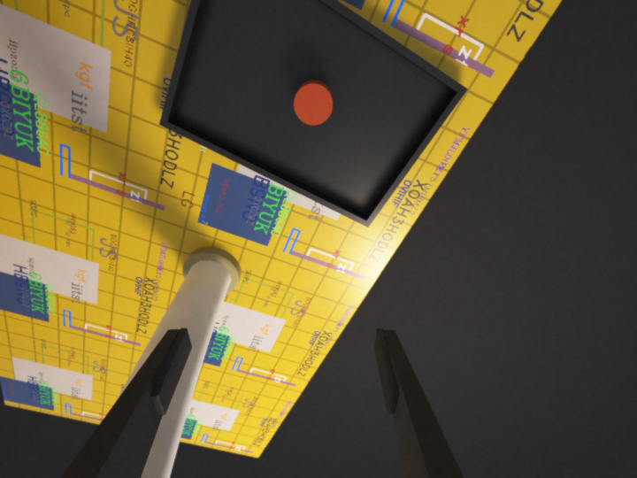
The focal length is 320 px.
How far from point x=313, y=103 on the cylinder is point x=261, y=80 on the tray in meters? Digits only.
0.074
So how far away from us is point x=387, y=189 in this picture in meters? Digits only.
0.425
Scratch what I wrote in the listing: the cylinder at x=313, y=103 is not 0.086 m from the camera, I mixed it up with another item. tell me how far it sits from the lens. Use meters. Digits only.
0.352
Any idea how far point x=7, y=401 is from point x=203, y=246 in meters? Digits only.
0.701
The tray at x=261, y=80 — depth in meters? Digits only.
0.373
